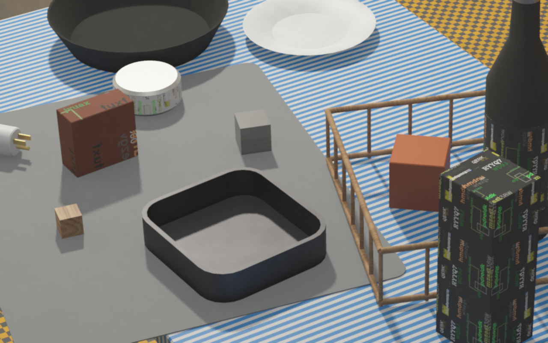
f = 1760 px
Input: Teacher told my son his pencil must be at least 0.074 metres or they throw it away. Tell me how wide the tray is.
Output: 0.17 metres
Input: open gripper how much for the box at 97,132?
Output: 0.09 metres
